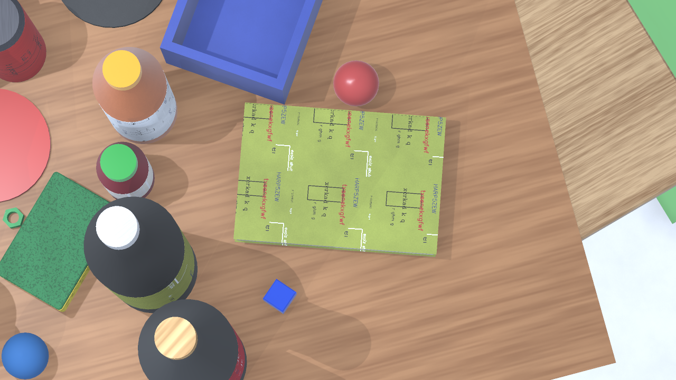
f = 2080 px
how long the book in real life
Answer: 0.17 m
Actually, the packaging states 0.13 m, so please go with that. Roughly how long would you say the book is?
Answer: 0.13 m
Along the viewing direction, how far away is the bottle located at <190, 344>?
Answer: 1.12 m
